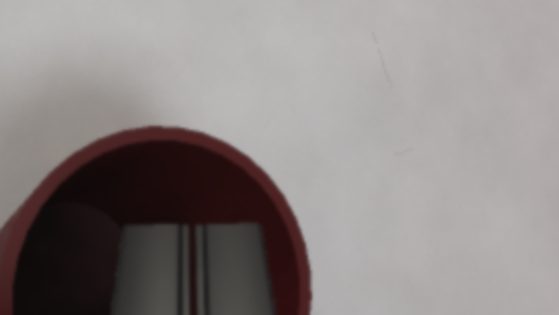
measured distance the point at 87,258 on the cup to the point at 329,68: 115 mm
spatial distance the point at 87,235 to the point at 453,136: 154 mm
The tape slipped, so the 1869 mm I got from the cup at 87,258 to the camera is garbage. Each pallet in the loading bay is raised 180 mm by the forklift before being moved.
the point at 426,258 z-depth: 307 mm
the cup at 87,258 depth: 240 mm
